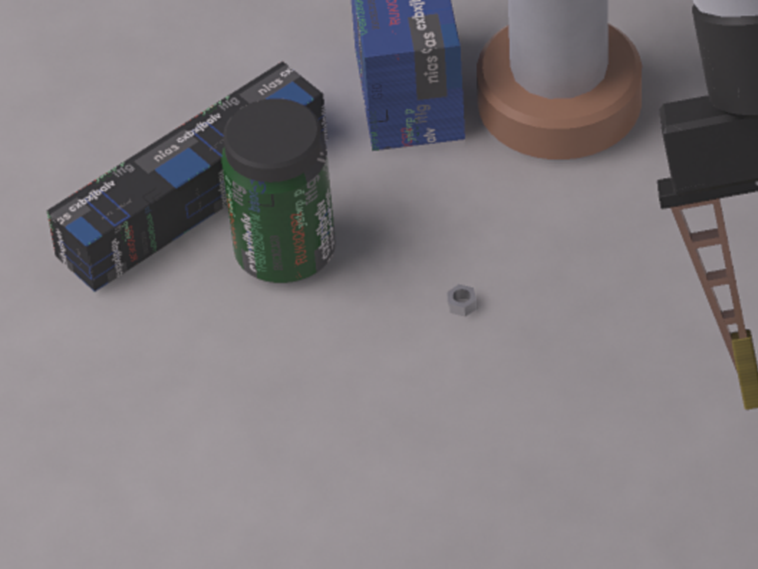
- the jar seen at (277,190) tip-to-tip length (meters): 0.11
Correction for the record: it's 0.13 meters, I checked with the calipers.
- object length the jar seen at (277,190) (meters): 0.13
